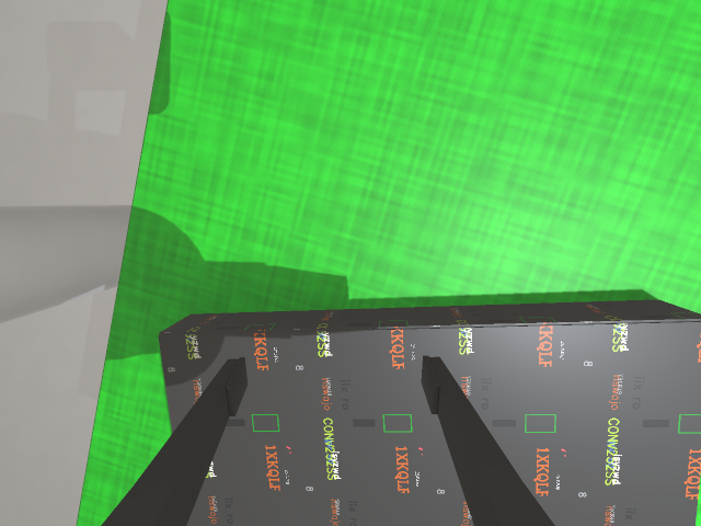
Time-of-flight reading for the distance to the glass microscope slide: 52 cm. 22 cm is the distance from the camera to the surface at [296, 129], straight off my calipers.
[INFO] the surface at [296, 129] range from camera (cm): 22
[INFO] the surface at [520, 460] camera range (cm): 20
